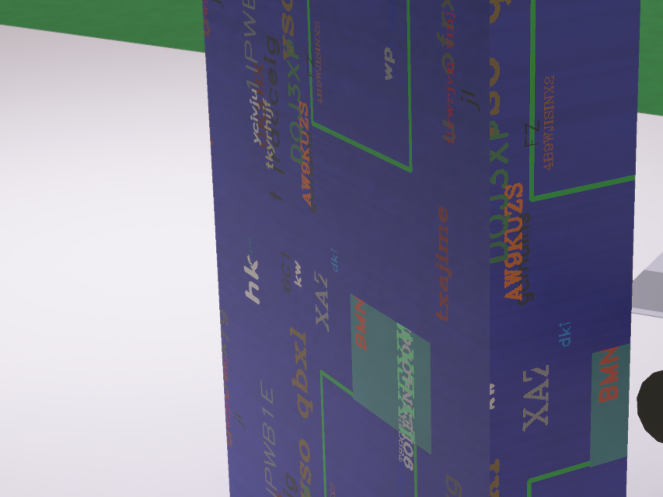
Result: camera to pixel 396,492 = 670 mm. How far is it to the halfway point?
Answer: 335 mm
